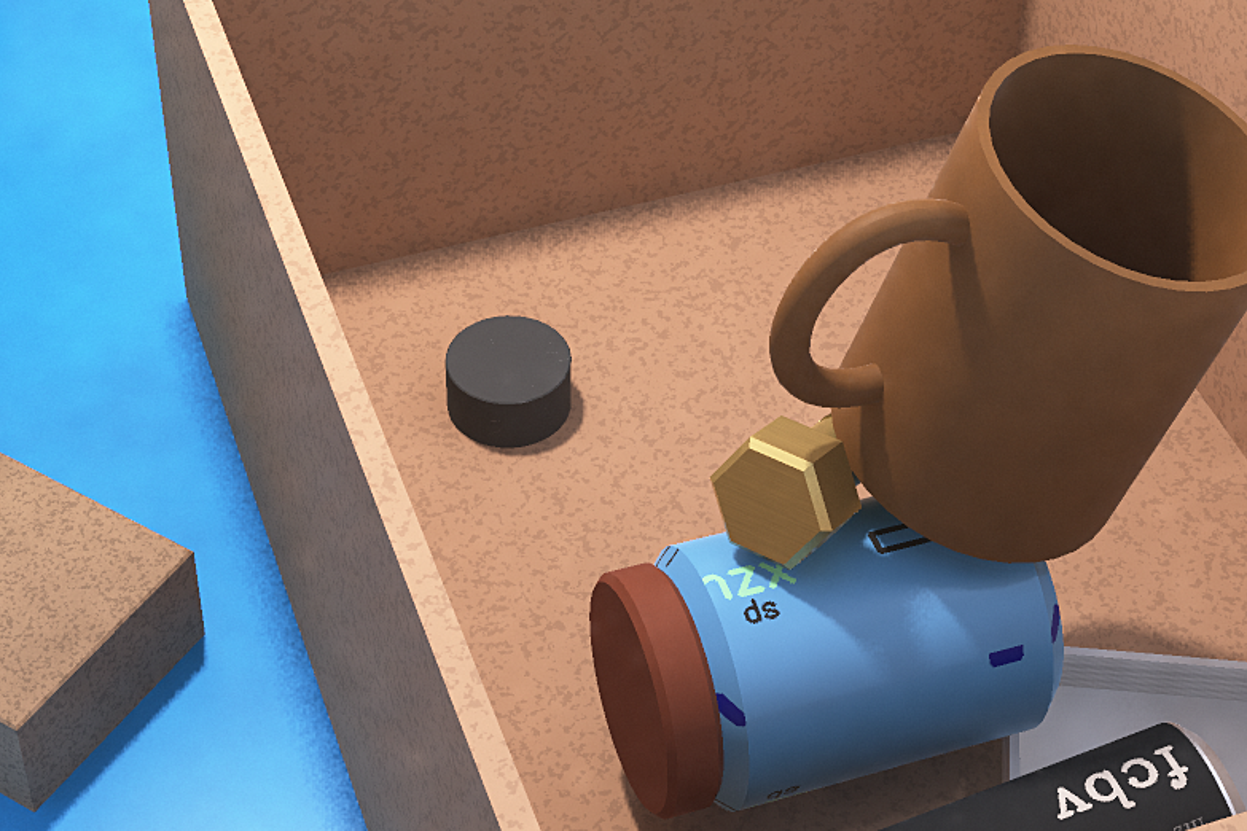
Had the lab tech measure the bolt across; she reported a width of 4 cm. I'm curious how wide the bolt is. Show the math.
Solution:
Real span ≈ 4.0 cm (your figure)
Answer: 4.0 cm
